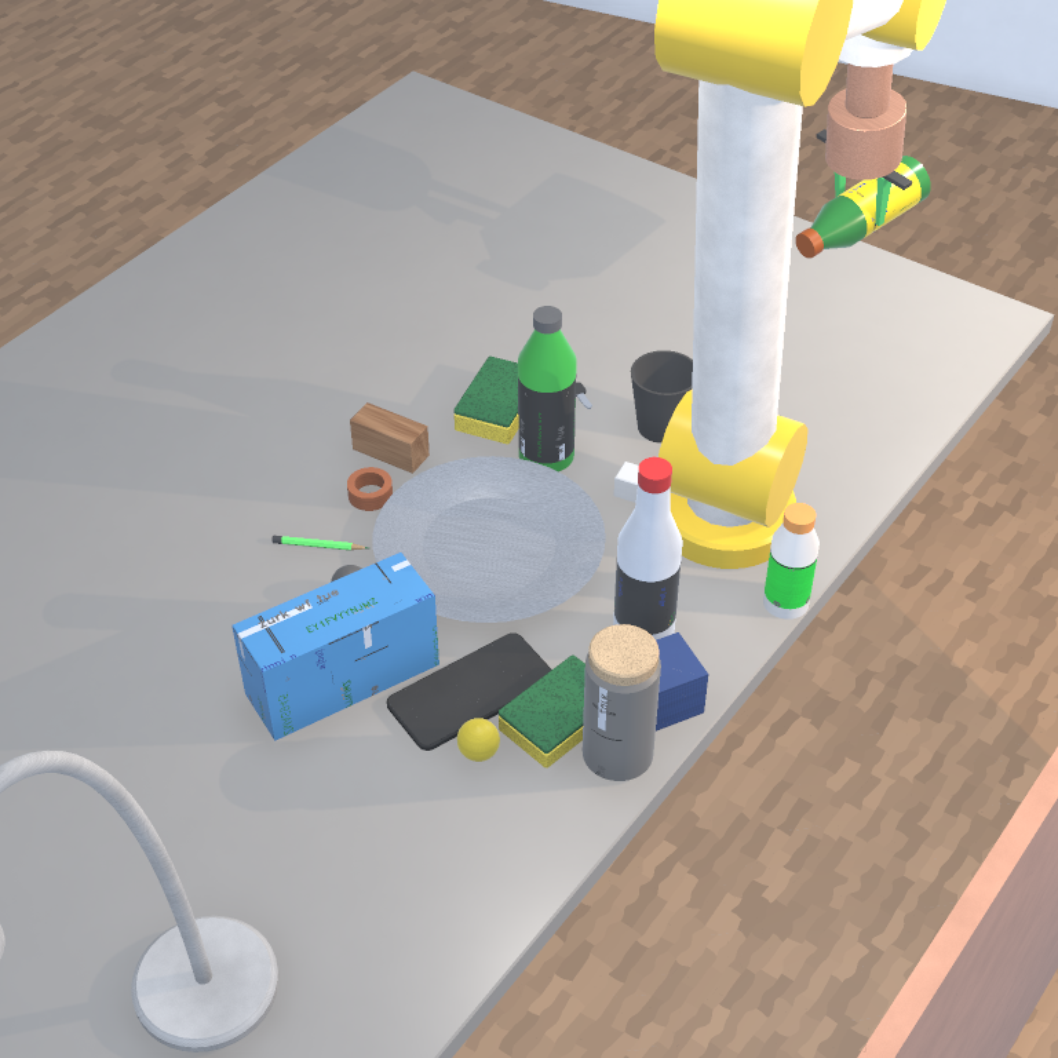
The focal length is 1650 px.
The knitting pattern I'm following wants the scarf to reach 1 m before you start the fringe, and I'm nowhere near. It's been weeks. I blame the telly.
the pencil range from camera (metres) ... 1.73
